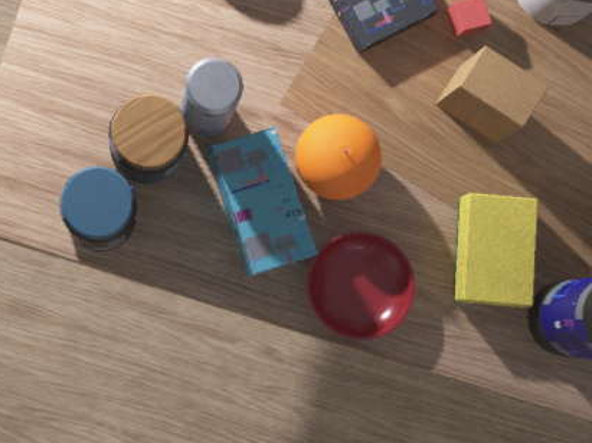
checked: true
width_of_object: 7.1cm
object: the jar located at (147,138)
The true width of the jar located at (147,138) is 7.1cm.
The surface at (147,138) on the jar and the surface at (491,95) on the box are 31.5cm apart.
